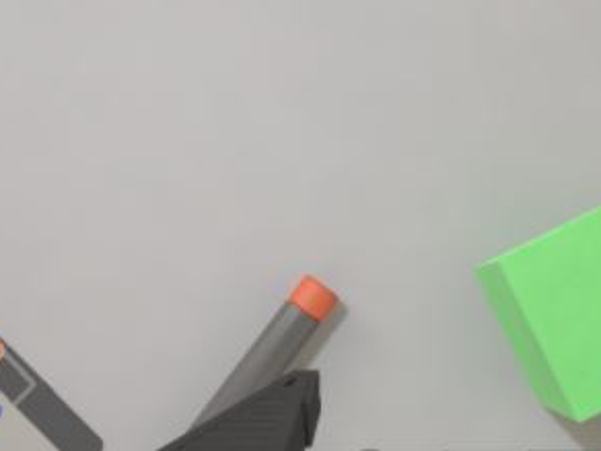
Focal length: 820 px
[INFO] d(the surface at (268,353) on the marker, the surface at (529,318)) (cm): 8.3
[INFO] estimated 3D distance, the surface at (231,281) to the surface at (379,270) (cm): 4.9
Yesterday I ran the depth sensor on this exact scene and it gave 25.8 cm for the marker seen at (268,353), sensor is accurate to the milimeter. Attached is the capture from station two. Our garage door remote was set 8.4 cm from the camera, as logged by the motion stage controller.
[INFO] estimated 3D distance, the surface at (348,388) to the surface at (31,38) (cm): 15.8
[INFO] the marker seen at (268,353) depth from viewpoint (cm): 25.8
